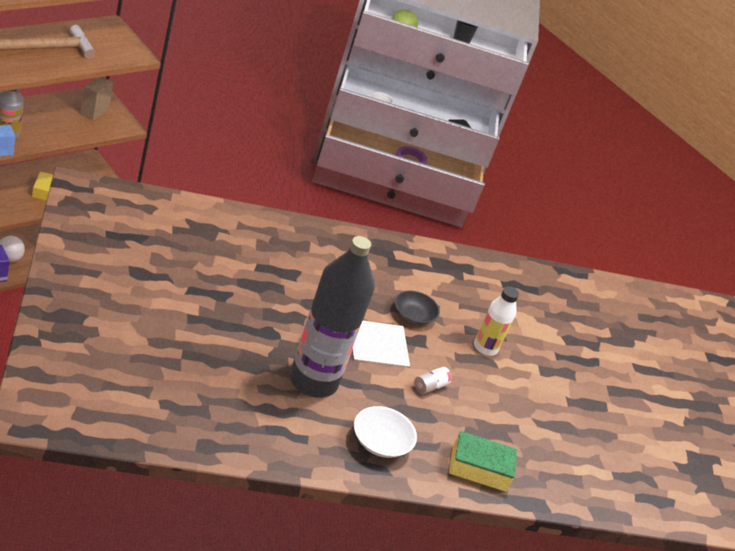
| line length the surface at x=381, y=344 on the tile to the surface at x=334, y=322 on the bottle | 0.27 meters |
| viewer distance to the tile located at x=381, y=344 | 2.28 meters |
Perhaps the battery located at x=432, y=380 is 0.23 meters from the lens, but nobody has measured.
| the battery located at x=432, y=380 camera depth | 2.21 meters |
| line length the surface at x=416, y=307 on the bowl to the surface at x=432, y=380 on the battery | 0.22 meters |
